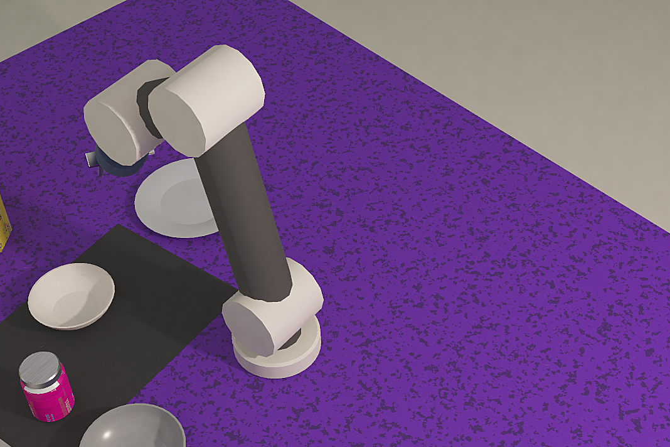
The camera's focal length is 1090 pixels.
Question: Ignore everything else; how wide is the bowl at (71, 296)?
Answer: 0.4ft

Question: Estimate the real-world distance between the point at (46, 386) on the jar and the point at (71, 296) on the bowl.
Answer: 0.8ft

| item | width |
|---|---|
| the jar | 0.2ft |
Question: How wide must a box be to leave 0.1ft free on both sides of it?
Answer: 0.4ft

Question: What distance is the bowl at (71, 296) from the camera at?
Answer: 5.6ft

